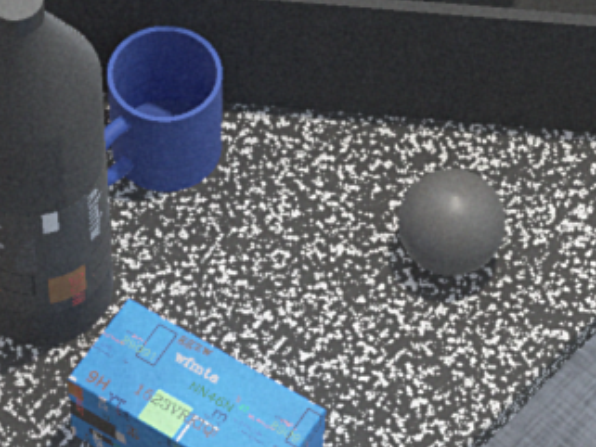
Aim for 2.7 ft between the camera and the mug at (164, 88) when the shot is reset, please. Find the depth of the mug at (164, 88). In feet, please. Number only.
6.4
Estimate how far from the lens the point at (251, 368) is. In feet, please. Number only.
5.9
